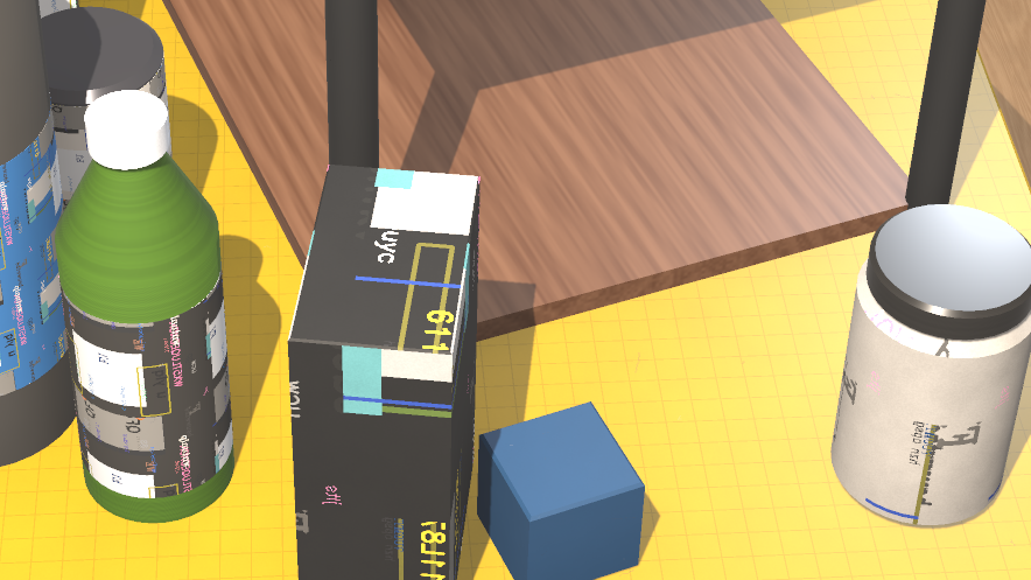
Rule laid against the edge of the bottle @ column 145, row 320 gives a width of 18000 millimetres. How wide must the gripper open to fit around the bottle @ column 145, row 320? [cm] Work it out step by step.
18000 millimetres can't be right, so I'll go by the picture.
Distance ≈ 94.0 cm
Edge pixels: (63, 312), (223, 300)
Size in the image = √((223 − 63)² + (312 − 300)²) = 160 px
Focal length ≈ 2470 px
Real size = distance × size in the image ÷ focal length = 94.0 × 160 ÷ 2470 = 6.1 cm
